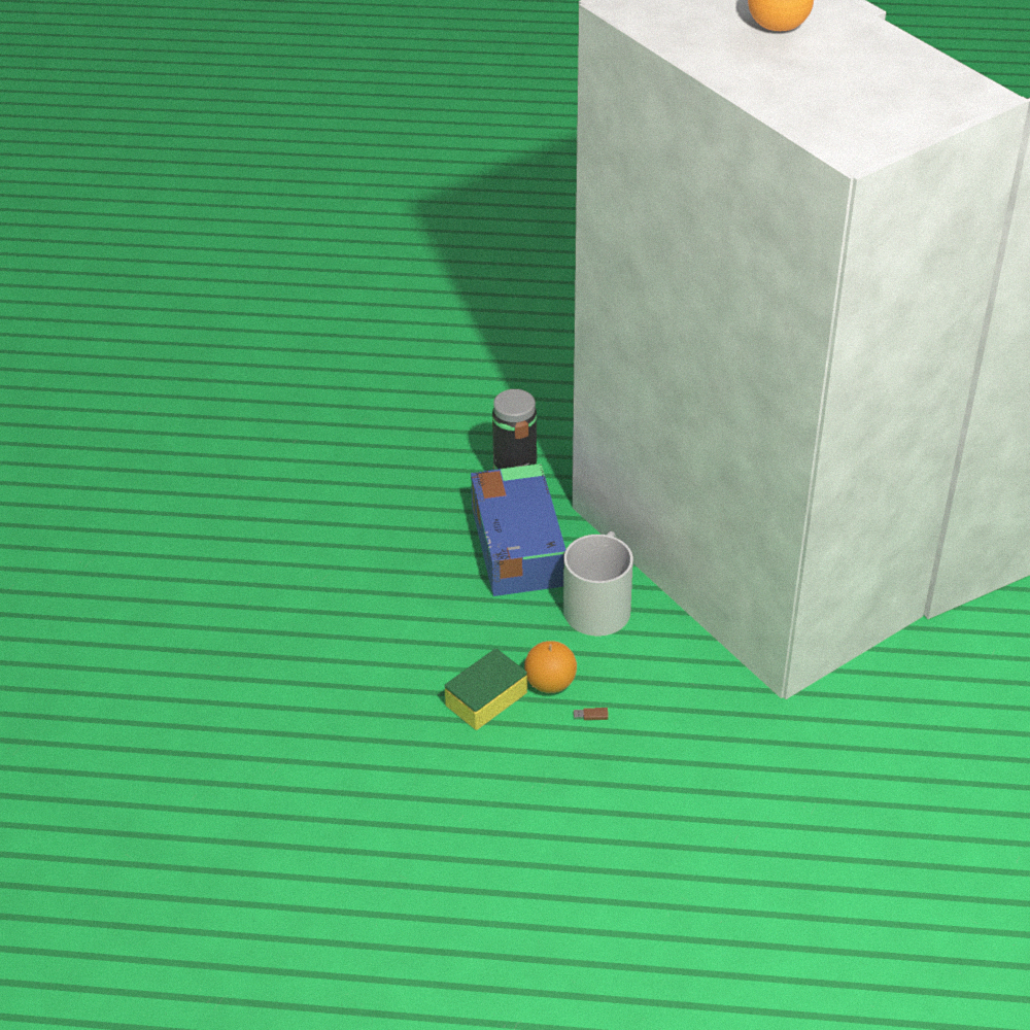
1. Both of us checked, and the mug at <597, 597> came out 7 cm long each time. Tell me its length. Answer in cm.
7
